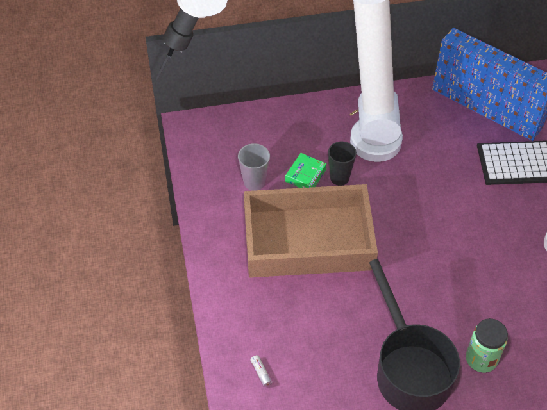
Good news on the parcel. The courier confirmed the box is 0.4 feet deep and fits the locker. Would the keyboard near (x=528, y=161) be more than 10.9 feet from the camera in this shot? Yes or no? No
